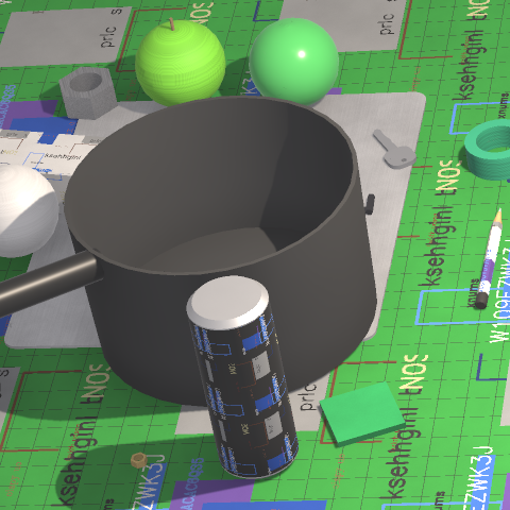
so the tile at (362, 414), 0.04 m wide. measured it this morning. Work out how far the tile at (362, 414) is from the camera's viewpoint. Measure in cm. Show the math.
True size = 4.0 cm (as stated)
Endpoints: (328, 424), (397, 404)
Size in the image = sqrt((397 - 328)^2 + (424 - 404)^2) = 72 px
Focal length ≈ 3620 px
Depth = focal length * true size / size in the image = 3620 * 4.0 / 72 = 201.1 cm
